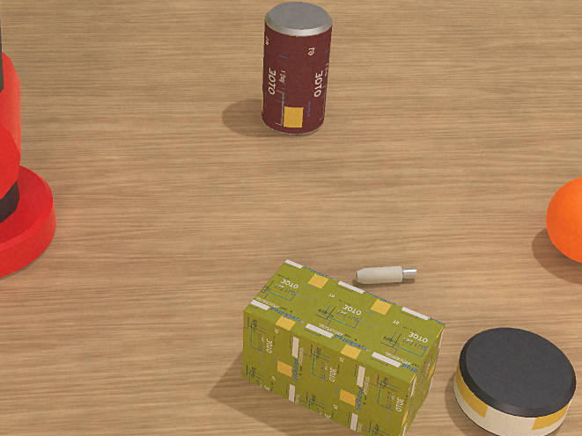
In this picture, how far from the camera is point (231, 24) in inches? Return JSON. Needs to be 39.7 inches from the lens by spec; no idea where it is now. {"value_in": 44}
